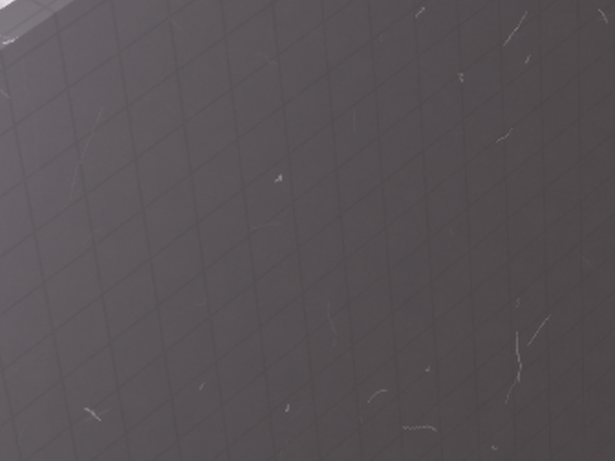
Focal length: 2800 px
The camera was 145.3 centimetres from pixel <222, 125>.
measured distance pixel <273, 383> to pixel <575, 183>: 27.1 centimetres
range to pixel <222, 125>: 145.3 centimetres
